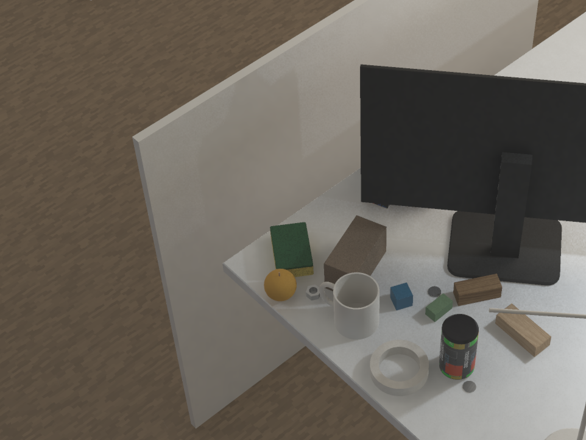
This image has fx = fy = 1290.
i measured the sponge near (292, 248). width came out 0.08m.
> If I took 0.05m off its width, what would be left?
0.03m.
